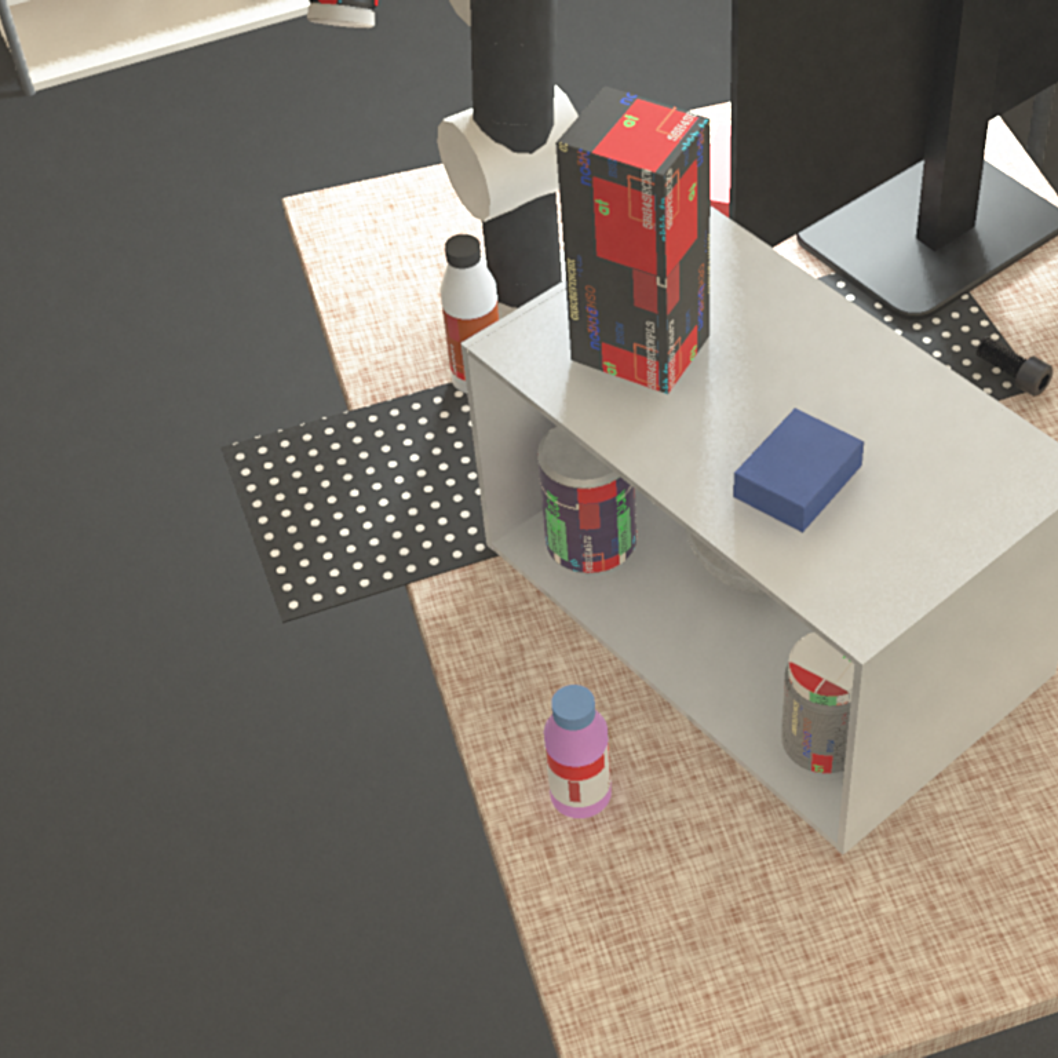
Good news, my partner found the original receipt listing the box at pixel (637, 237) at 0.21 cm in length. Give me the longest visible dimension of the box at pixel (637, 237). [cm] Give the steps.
0.21 cm can't be right, so I'll go by the picture.
Distance ≈ 133.1 cm
Endpoints: (633, 95), (633, 382)
Size in the image = 382 − 95 = 287 px
Focal length ≈ 1950 px
Actual size = distance × size in the image ÷ focal length = 133.1 × 287 ÷ 1950 = 19.6 cm
